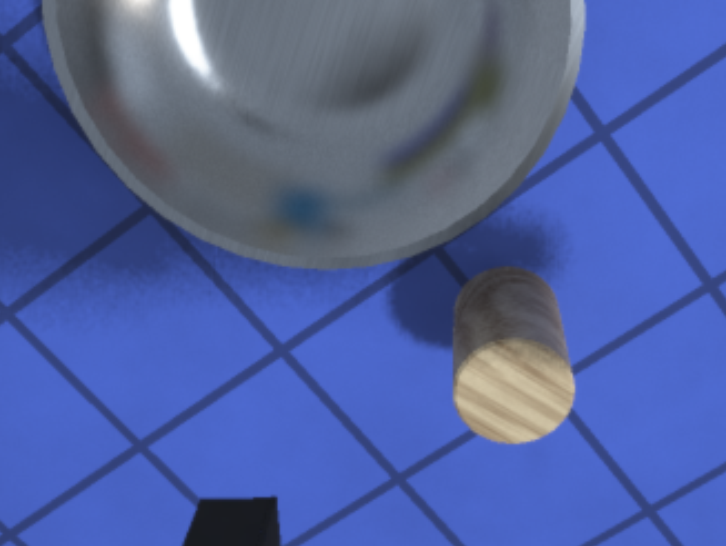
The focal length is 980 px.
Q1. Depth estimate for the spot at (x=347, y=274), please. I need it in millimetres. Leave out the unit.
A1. 265

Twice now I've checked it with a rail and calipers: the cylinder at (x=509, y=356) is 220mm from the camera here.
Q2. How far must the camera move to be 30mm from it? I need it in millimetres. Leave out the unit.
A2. 190

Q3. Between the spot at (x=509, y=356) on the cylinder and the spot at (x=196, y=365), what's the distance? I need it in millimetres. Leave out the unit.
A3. 96

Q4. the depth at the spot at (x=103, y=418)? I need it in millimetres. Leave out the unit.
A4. 285

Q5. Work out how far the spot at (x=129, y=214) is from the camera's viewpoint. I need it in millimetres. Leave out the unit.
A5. 258

